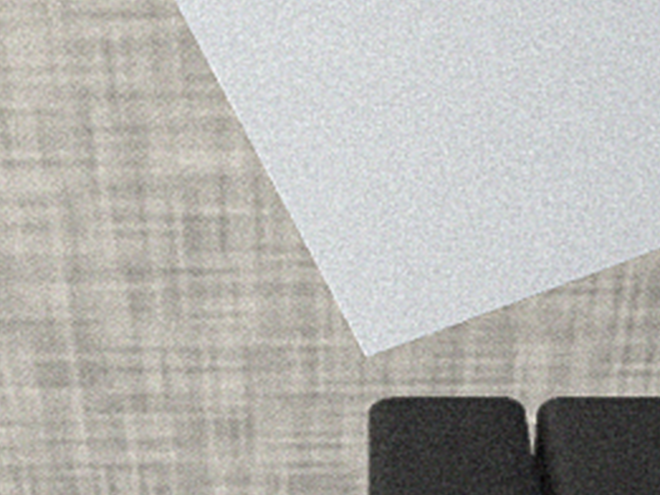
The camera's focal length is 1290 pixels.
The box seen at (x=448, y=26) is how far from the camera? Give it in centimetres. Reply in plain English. The camera sees the box seen at (x=448, y=26) at a depth of 30.1 cm.
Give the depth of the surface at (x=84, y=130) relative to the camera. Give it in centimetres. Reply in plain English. Seen from the camera, the surface at (x=84, y=130) lies at a depth of 33.8 cm.
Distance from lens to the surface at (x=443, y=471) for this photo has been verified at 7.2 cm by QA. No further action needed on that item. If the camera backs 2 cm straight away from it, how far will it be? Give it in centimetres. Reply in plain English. That would be 9.2 cm.
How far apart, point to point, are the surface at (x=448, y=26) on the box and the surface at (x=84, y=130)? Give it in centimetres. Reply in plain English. The segment joining the surface at (x=448, y=26) on the box and the surface at (x=84, y=130) has a length of 10.1 cm.
